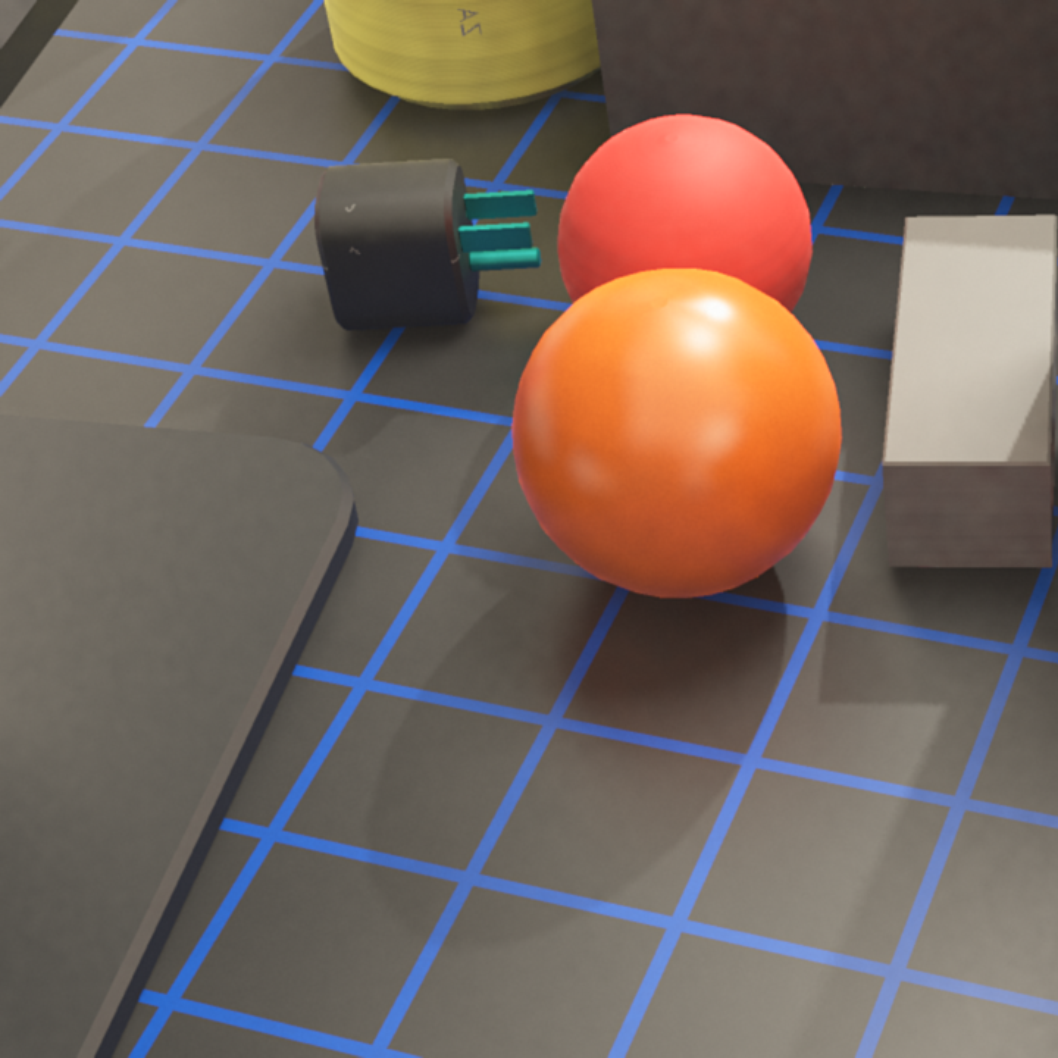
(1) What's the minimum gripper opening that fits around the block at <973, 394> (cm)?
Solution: 3.4
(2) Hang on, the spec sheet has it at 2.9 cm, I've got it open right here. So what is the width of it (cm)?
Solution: 2.9
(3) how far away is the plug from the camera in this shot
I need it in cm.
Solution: 53
